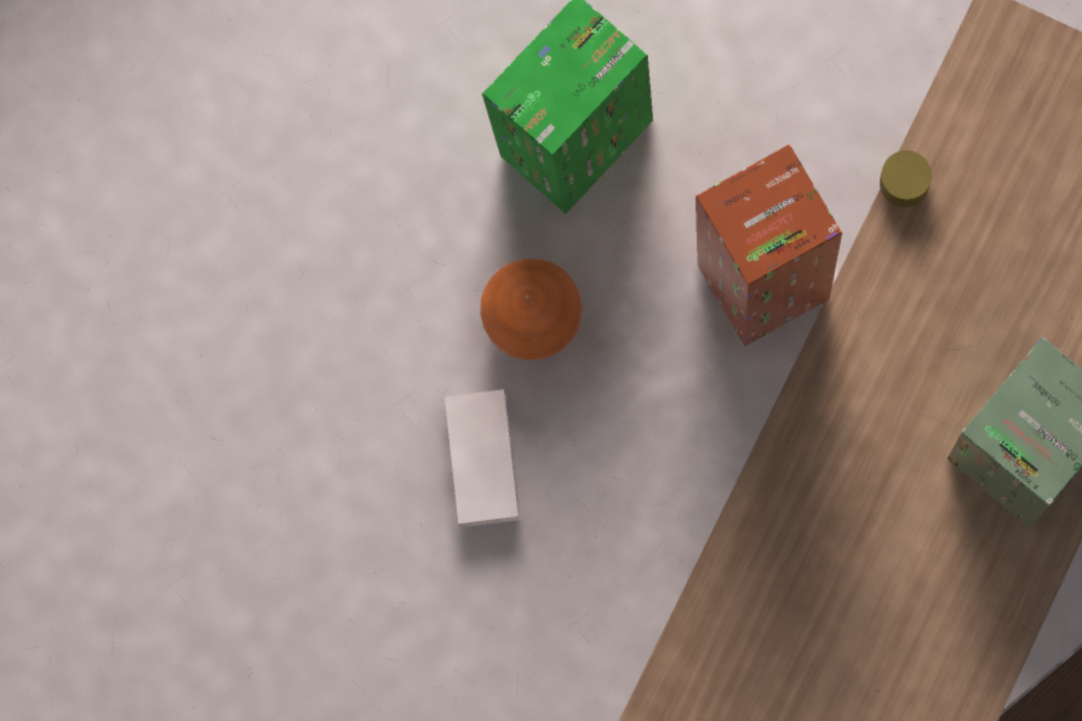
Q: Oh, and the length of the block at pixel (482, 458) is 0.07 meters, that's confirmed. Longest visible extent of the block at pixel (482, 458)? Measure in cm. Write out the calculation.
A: Actual size = 7.0 cm (from the question)
Answer: 7.0 cm
